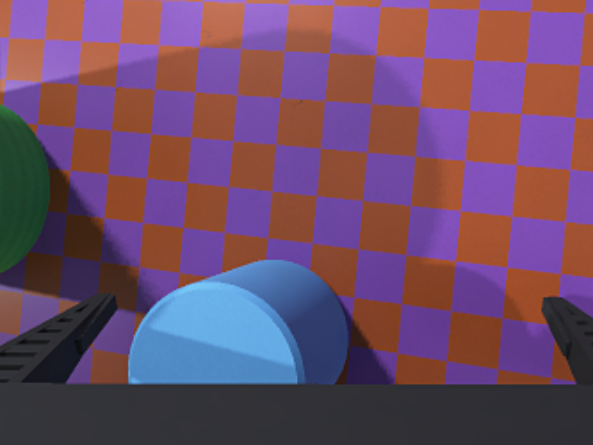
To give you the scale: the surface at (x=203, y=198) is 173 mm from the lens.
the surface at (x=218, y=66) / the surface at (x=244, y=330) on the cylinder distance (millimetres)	81
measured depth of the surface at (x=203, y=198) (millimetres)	173
